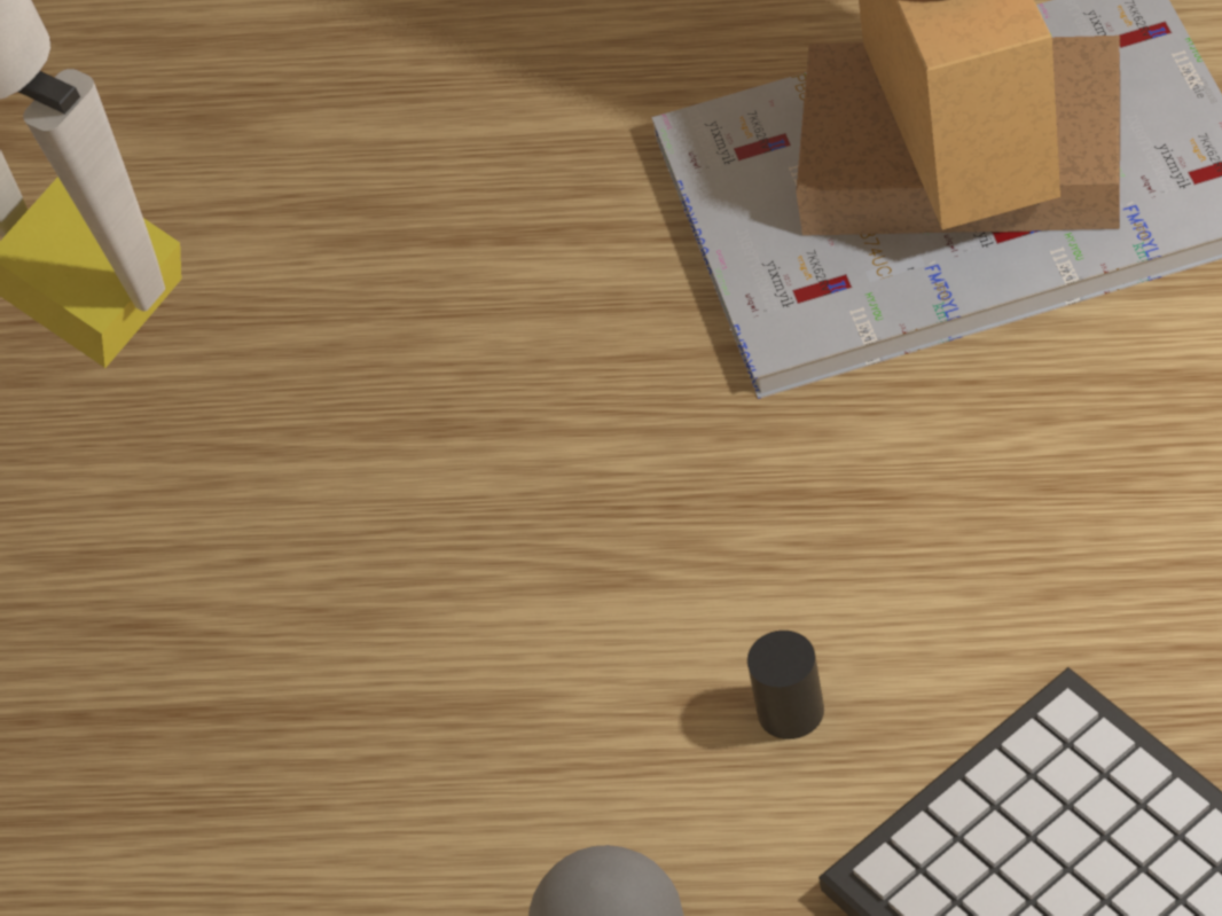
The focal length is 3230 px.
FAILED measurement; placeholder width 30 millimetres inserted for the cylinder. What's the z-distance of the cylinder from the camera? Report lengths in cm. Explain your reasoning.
Physical span ≈ 2.5 cm
Edge pixels: (753, 690), (818, 679)
Span in pixels = √((818 − 753)² + (690 − 679)²) = 66 px
Depth = focal length × physical span ÷ span in pixels = 3230 × 2.5 ÷ 66 = 122.3 cm
